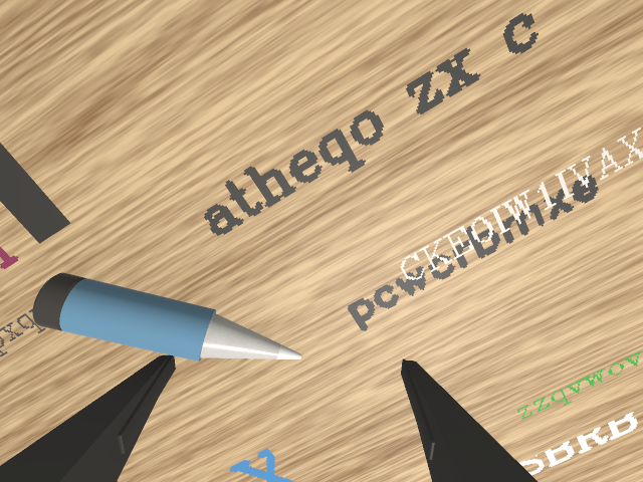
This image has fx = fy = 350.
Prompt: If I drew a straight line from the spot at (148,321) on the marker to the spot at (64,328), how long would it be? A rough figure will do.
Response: 3 centimeters.

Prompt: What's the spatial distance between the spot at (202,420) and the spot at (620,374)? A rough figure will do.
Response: 18 centimeters.

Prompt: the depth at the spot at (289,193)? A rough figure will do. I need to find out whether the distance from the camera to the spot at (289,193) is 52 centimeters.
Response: 12 centimeters.

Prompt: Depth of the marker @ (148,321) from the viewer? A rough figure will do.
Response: 12 centimeters.

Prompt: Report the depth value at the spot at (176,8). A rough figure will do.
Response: 10 centimeters.

